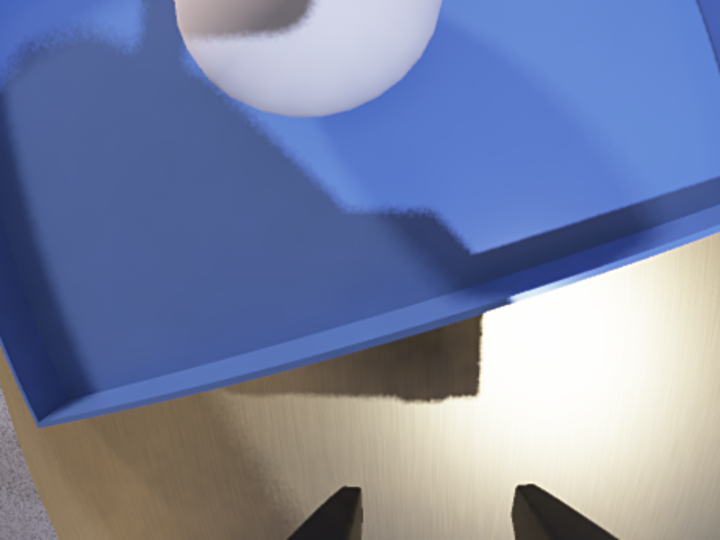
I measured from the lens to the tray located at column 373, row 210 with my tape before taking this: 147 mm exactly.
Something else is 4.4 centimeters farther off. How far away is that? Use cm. 19.1
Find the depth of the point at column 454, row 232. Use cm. 14.6
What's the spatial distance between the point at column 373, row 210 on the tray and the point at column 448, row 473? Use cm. 10.2
